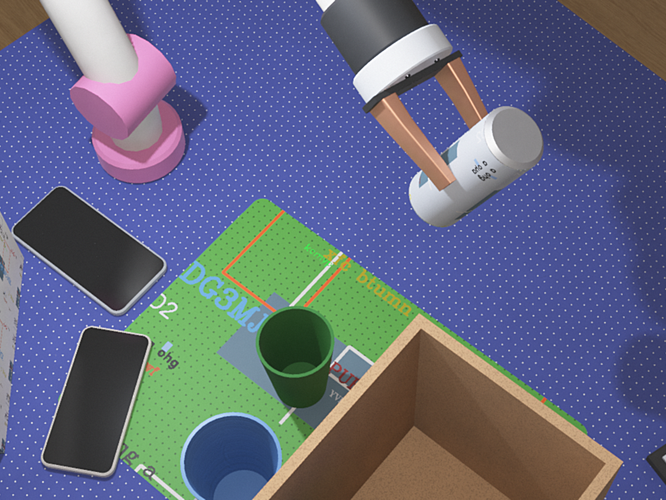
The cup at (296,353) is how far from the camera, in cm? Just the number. 121
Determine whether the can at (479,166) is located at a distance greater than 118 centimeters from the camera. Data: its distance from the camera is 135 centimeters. Yes
